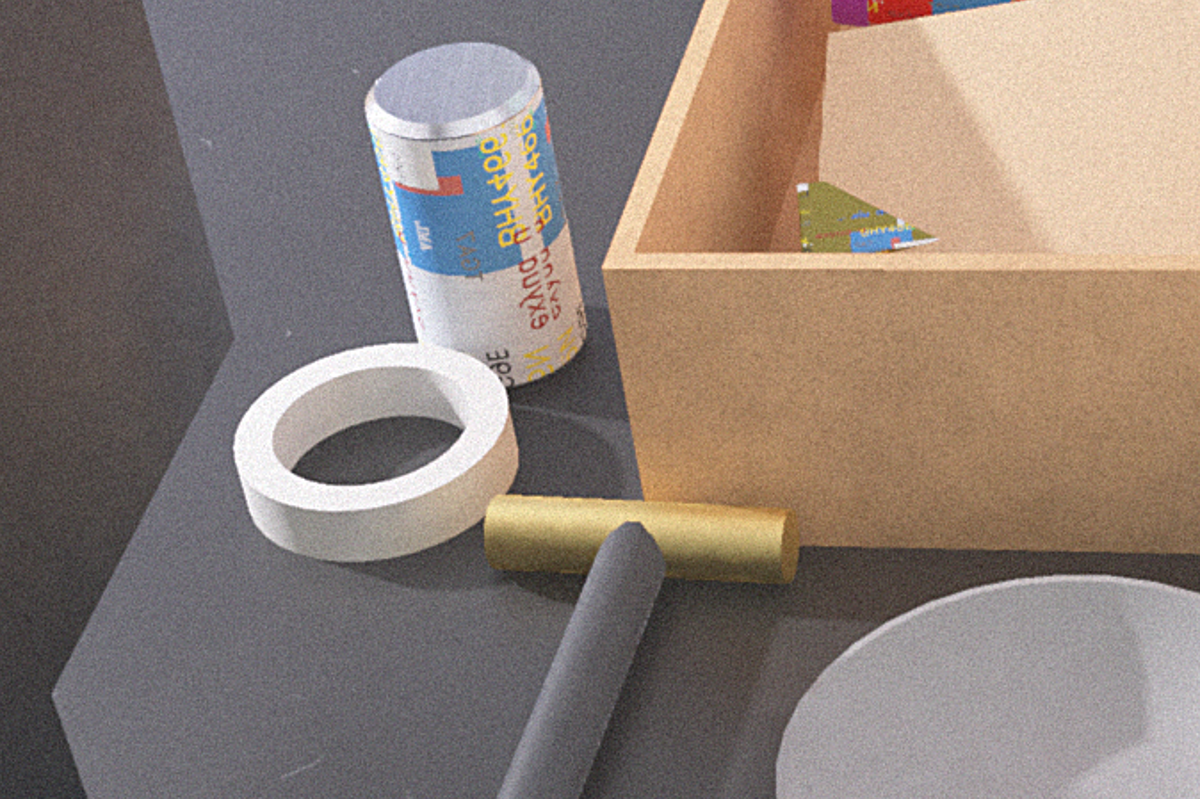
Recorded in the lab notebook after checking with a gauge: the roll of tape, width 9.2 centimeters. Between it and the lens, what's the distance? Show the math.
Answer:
Physical size ≈ 9.2 cm (given)
Endpoints: (244, 486), (510, 419)
Apparent size = √((510 − 244)² + (486 − 419)²) = 274 px
Focal length ≈ 3290 px
Distance from the camera = focal length × physical size ÷ apparent size = 3290 × 9.2 ÷ 274 = 110.5 cm
